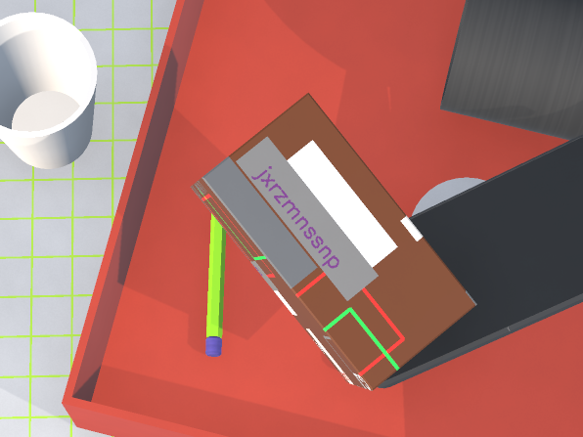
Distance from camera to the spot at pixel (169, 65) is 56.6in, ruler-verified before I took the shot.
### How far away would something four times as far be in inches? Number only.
226.4

